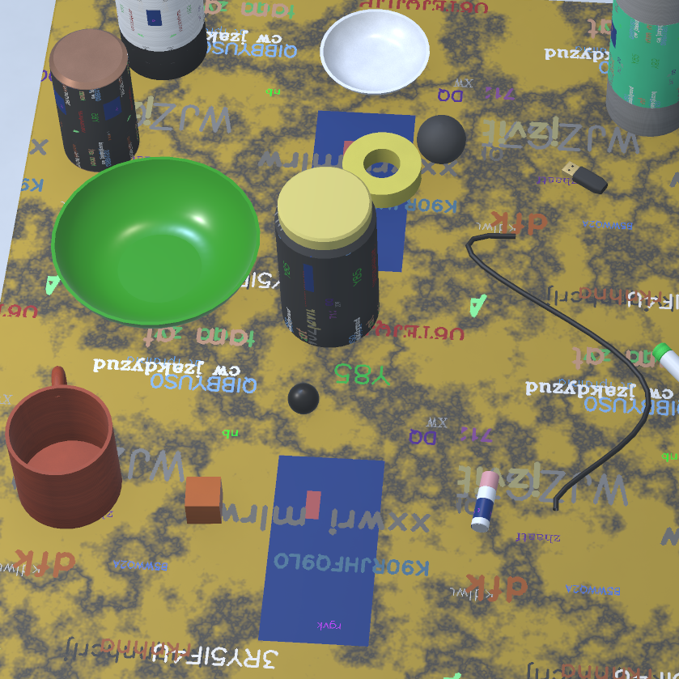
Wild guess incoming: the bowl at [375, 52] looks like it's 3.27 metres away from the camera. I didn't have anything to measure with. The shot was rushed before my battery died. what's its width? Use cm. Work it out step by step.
Distance: about 257.7 cm
Edges: (320, 52), (429, 52)
Size in the image = 429 - 320 = 109 px
Focal length: about 2900 px
Physical size = distance * size in the image / focal length = 257.7 * 109 / 2900 = 9.7 cm
